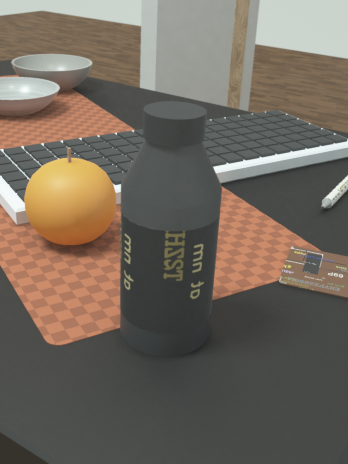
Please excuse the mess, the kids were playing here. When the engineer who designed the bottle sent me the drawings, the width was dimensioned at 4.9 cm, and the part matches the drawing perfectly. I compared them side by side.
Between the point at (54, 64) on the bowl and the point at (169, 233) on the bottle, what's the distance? 61.5 cm
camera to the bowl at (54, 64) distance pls 82.8 cm
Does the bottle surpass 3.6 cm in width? yes
